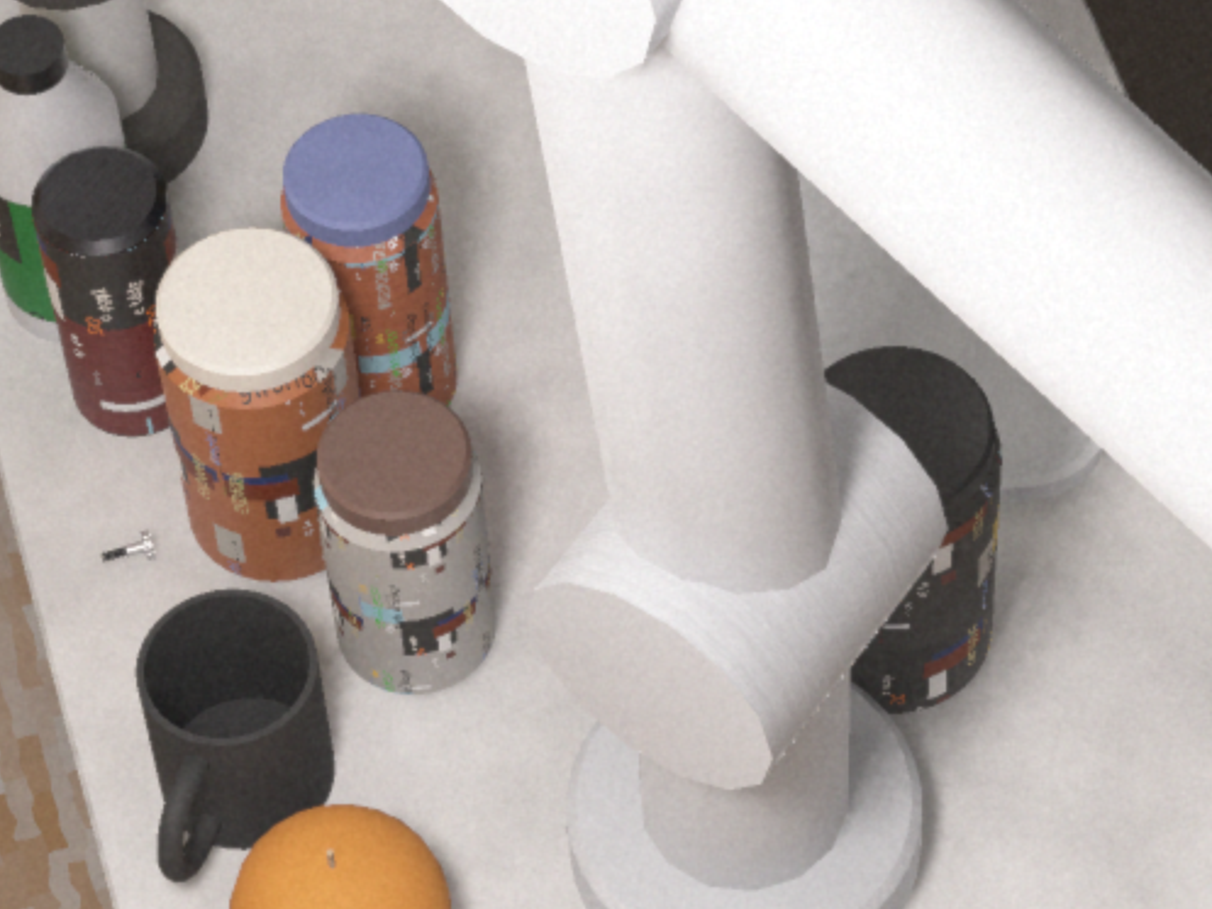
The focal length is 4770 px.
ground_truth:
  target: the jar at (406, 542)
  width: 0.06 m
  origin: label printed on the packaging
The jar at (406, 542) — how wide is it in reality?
0.06 m

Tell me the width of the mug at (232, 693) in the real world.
0.07 m

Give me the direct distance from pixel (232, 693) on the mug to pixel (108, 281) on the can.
0.17 m

